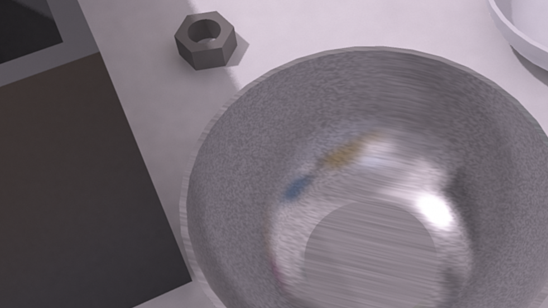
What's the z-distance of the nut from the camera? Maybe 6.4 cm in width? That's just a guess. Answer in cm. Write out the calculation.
Actual size ≈ 3.6 cm
Edges: (176, 45), (235, 36)
Size in the image = √((235 - 176)² + (45 - 36)²) = 60 px
Focal length ≈ 740 px
Depth = focal length · actual size / size in the image = 740 · 3.6 / 60 = 44.4 cm
